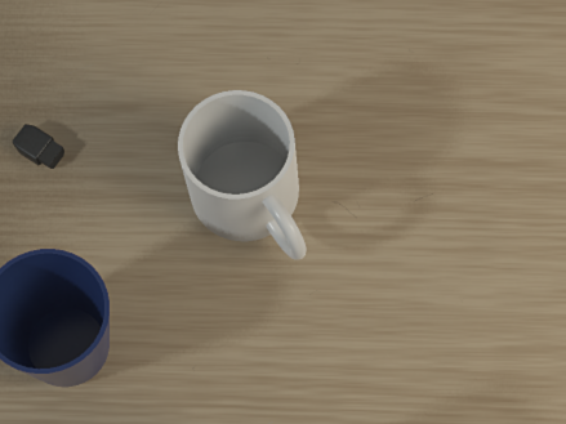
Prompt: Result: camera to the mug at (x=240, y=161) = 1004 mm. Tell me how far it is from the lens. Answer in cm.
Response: 100.4 cm

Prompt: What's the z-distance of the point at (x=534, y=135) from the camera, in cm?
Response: 100.6 cm

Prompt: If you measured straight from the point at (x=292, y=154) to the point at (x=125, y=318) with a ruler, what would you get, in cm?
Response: 14.2 cm

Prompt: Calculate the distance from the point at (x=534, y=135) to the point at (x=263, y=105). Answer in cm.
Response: 17.1 cm

